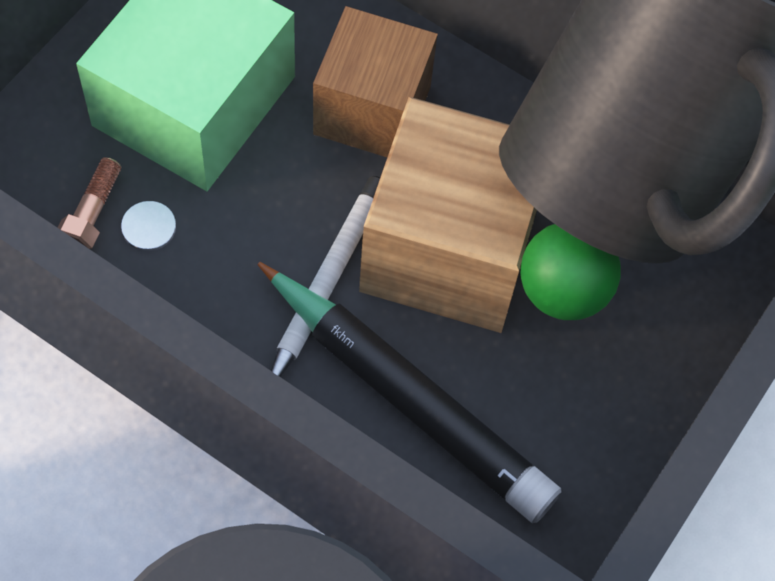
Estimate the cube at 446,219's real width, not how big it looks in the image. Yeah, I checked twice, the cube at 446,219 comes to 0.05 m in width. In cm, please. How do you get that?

Physical size ~ 5.0 cm (from the question)
There's nothing to calculate: the width is 5.0 cm.
